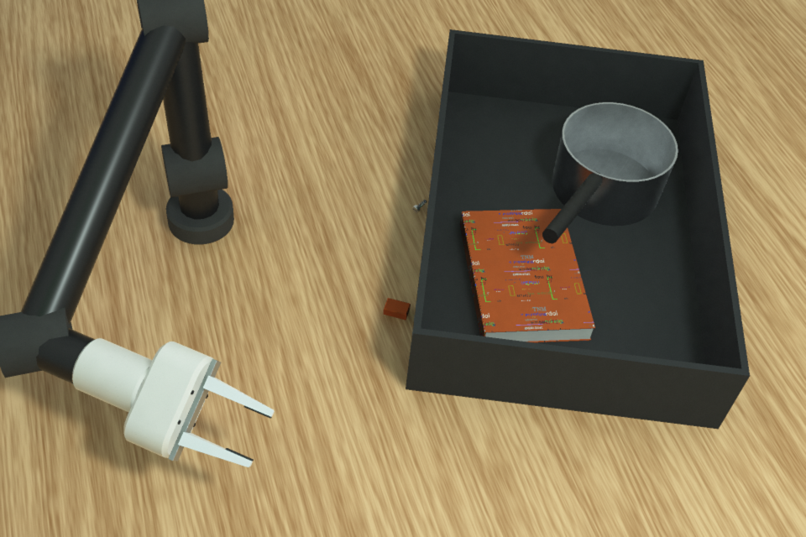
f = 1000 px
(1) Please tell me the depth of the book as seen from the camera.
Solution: 1.37 m
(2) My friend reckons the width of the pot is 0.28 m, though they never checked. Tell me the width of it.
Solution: 0.16 m
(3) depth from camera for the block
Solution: 1.34 m
